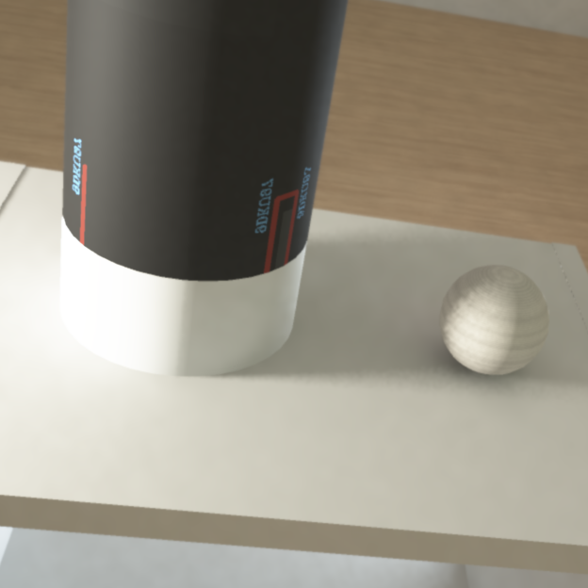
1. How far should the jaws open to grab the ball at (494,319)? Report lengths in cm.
4.1cm
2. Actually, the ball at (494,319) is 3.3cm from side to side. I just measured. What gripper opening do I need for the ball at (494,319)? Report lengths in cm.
3.3cm
